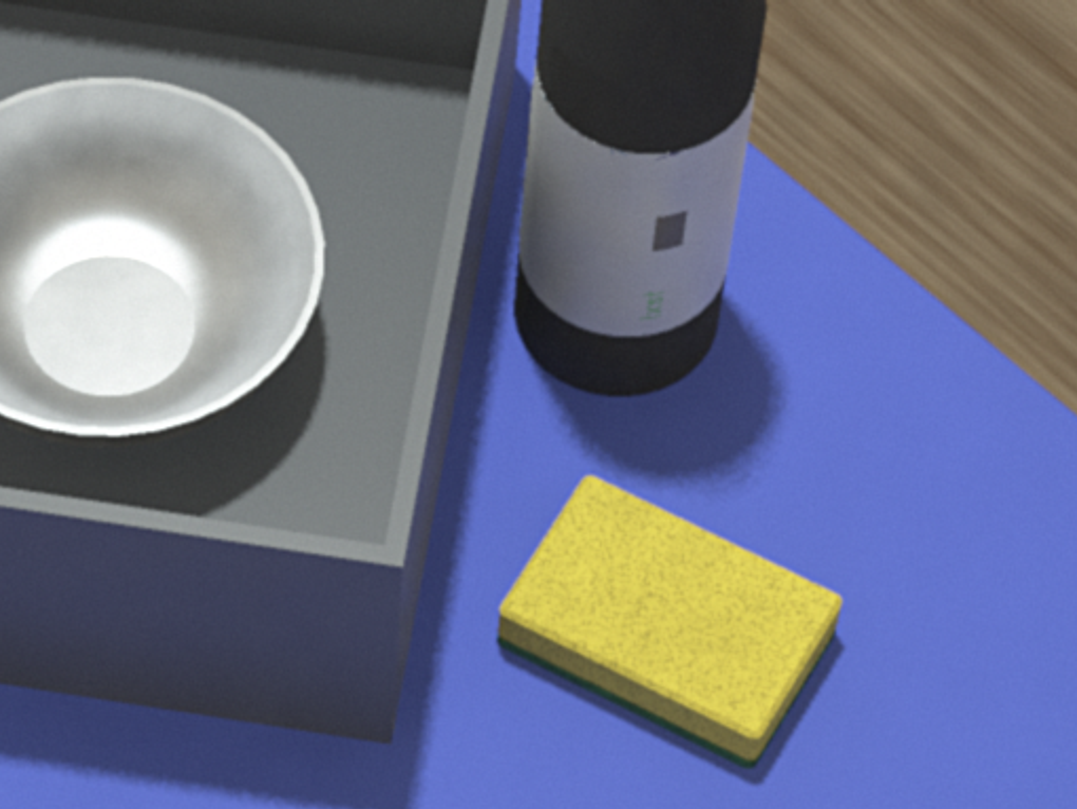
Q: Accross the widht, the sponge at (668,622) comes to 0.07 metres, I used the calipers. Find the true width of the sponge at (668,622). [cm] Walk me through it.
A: Real span = 7.0 cm (your figure)
There's nothing to calculate: the width is 7.0 cm.
